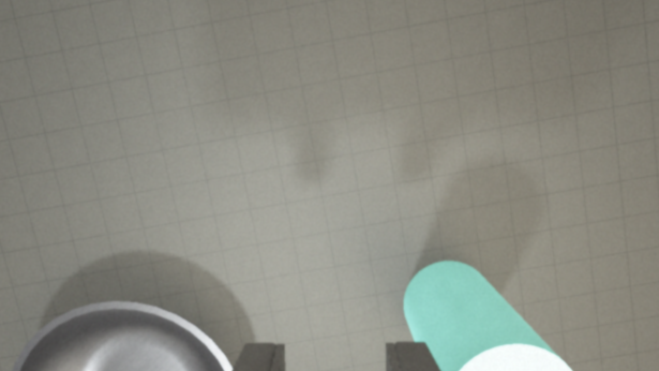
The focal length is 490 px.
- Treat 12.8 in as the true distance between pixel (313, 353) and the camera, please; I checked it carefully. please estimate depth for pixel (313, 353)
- 12.8 in.
